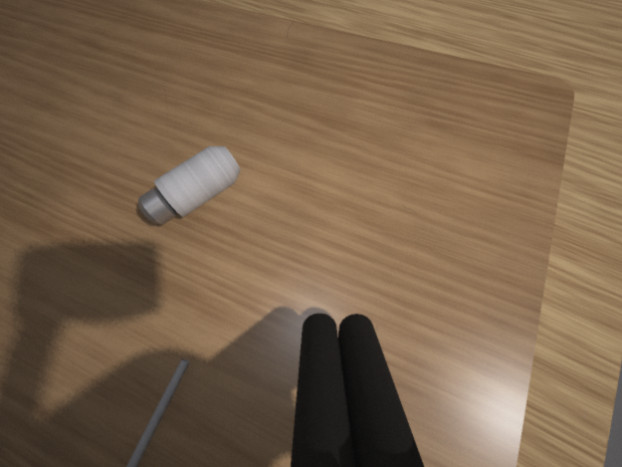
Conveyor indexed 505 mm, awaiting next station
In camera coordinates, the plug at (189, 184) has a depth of 156 mm.
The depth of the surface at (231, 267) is 160 mm.
